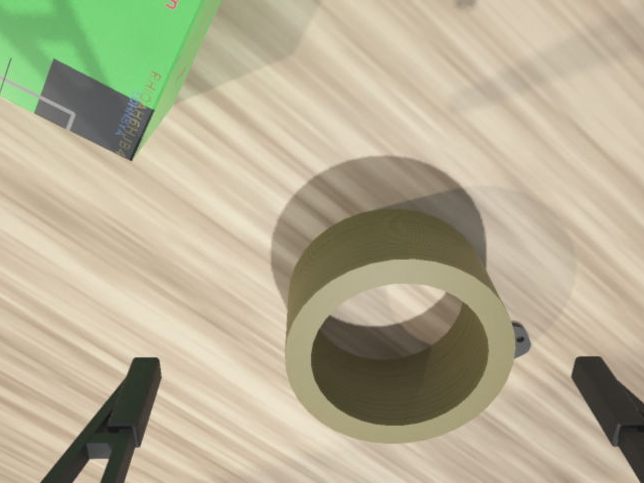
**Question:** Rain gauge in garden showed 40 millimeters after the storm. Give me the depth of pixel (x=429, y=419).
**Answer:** 283 millimeters

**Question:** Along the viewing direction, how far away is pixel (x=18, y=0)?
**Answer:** 176 millimeters

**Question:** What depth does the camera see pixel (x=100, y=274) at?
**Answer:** 299 millimeters

